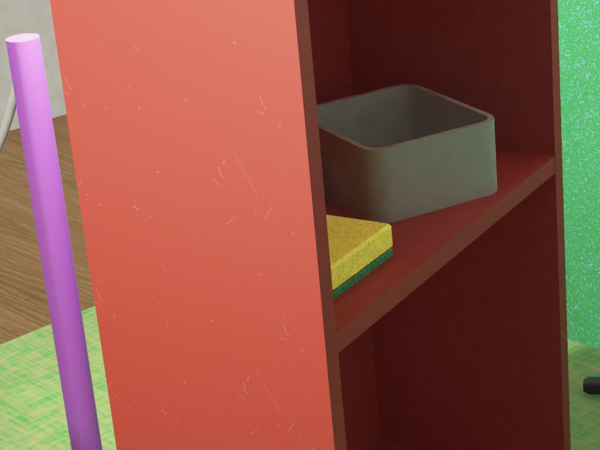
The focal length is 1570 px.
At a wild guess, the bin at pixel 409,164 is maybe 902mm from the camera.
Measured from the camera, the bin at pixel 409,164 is 1157mm away.
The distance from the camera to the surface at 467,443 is 1420mm.
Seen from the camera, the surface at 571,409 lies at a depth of 1522mm.
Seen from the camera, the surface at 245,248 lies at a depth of 992mm.
